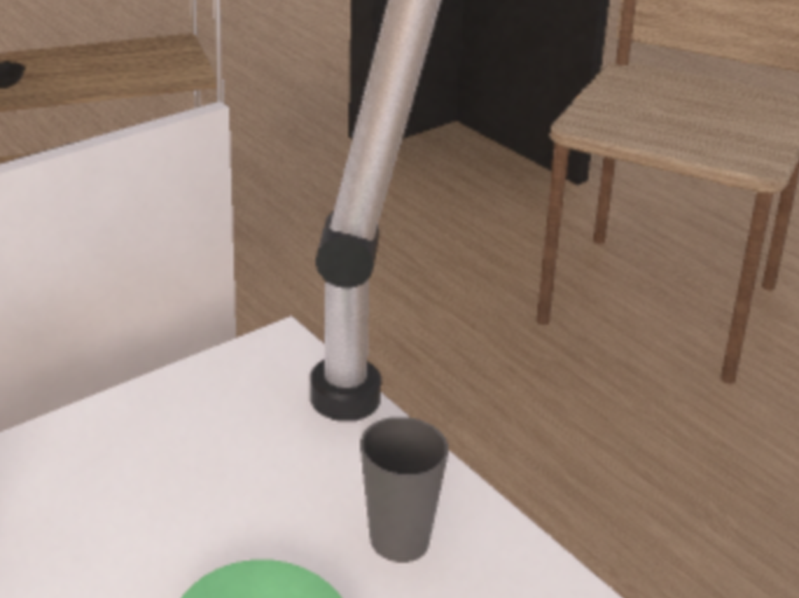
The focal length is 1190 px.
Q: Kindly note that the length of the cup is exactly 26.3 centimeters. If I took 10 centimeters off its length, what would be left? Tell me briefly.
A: That would be 16.3 centimeters.
